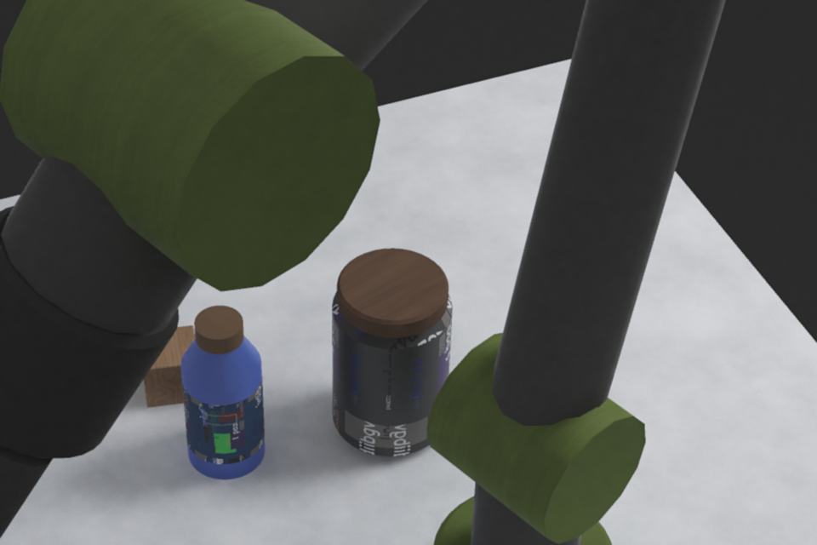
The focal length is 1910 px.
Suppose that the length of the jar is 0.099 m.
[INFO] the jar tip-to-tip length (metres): 0.099
